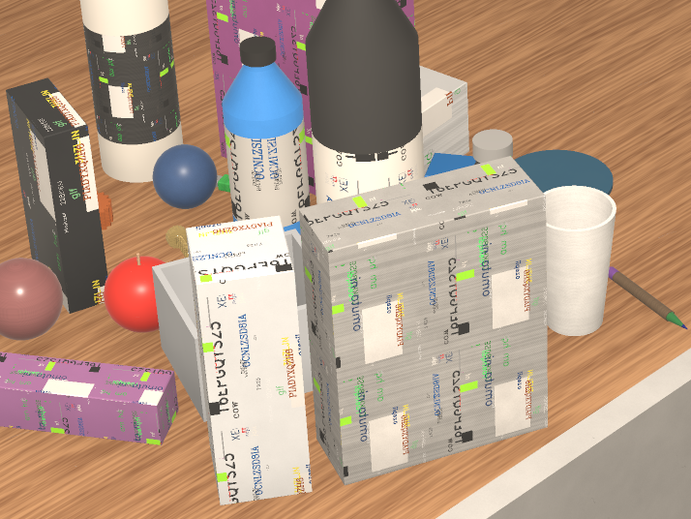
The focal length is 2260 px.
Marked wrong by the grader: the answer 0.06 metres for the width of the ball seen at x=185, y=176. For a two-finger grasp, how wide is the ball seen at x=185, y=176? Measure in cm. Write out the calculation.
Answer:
Depth ≈ 196.3 cm
Edge pixels: (162, 199), (207, 154)
Size in pixels = √((207 − 162)² + (199 − 154)²) = 64 px
Physical size = depth × size in pixels ÷ focal length = 196.3 × 64 ÷ 2260 = 5.6 cm
